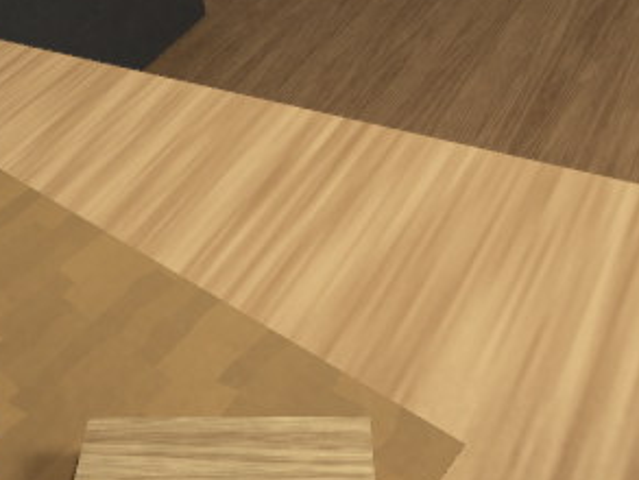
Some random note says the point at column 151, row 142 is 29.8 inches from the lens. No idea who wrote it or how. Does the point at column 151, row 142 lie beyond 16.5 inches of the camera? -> no
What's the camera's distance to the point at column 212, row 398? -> 7.2 inches
